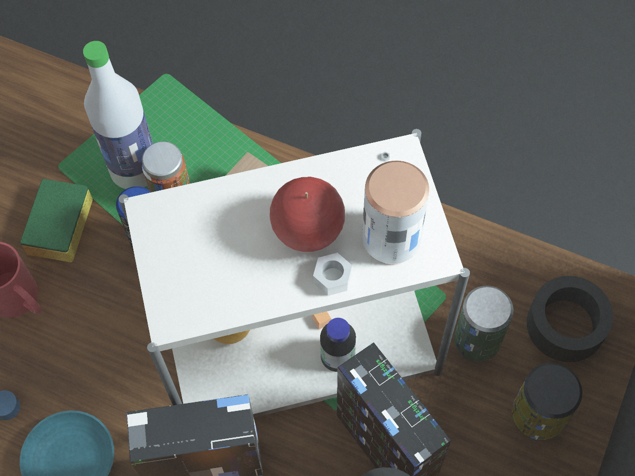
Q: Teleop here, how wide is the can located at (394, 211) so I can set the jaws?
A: 63 millimetres.
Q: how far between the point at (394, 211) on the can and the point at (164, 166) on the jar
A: 513 millimetres.
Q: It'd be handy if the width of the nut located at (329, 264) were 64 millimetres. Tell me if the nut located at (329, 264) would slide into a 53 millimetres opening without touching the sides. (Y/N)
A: Y.
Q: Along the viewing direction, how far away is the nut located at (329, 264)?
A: 1168 millimetres.
